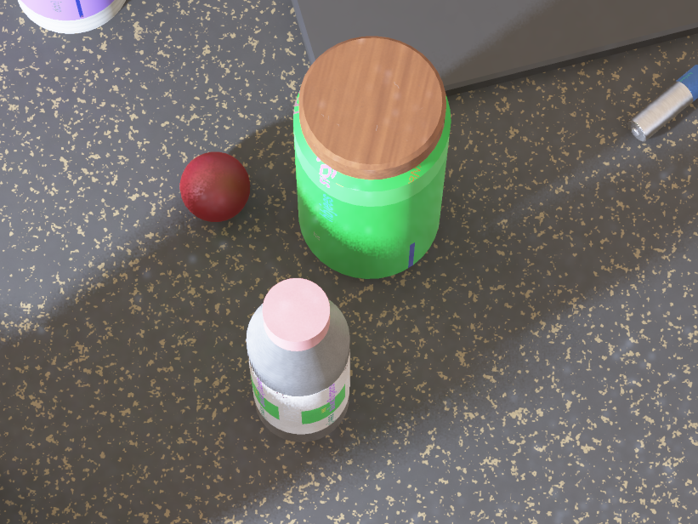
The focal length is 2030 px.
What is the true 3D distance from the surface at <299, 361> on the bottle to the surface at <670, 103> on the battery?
Roughly 0.275 m in a straight line.
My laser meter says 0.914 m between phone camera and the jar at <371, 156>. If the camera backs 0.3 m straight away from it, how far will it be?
That comes to 1.214 m.
